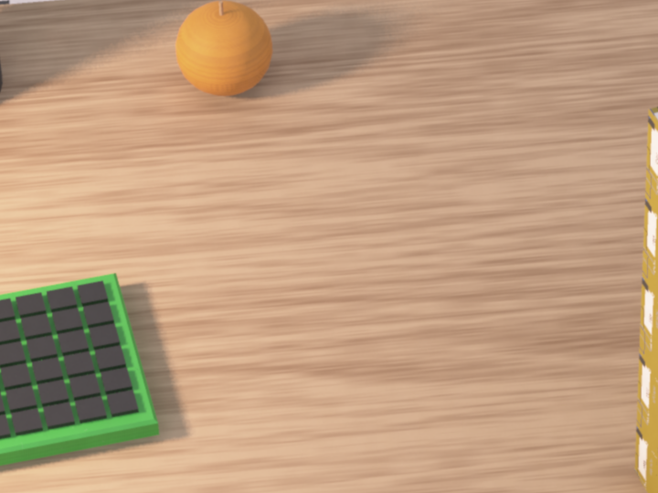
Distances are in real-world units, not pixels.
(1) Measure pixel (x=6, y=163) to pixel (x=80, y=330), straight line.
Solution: around 18 centimetres
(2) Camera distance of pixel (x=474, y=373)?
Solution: around 214 centimetres
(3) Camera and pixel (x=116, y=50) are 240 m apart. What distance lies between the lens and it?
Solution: About 237 centimetres, going by the photo. Is 240 m a typo?
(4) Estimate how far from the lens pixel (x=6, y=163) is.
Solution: around 229 centimetres
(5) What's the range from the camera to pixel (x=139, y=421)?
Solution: around 211 centimetres
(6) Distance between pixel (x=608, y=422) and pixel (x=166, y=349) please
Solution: around 27 centimetres
